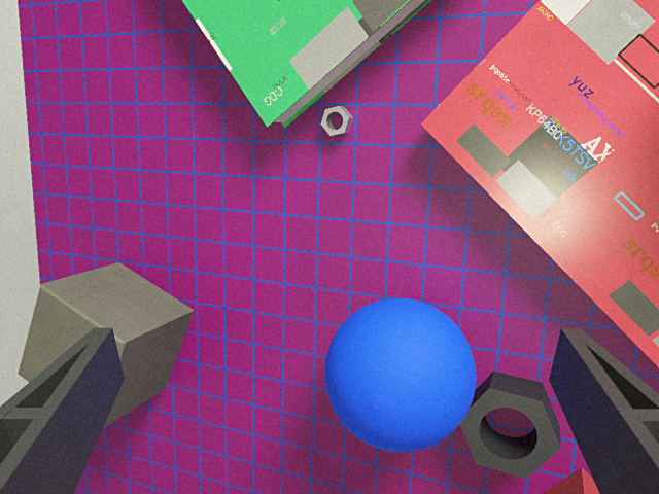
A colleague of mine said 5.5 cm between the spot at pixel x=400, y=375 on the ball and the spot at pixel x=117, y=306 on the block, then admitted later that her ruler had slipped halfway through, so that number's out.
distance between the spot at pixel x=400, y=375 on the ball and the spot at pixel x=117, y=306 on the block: 16.4 cm
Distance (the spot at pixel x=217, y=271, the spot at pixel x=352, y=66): 13.5 cm
